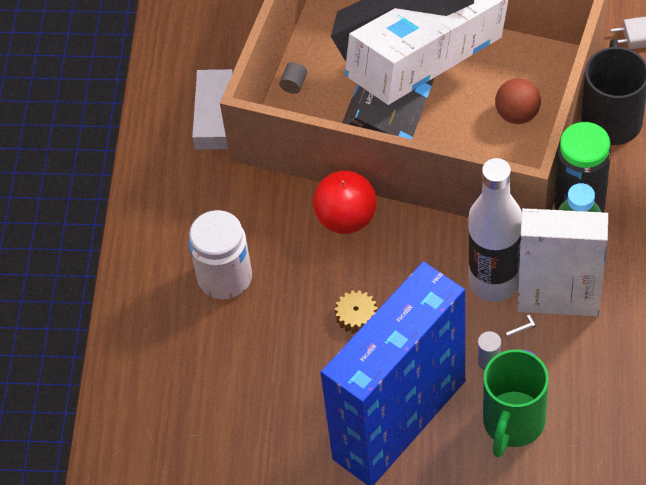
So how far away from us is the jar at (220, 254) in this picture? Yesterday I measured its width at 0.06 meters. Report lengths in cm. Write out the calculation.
Actual size = 6.0 cm (from the question)
Edge pixels: (193, 260), (247, 249)
Size in pixels = √((247 - 193)² + (260 - 249)²) = 55 px
Focal length ≈ 1930 px
Distance from the camera = focal length · actual size / size in pixels = 1930 · 6.0 / 55 = 210.5 cm
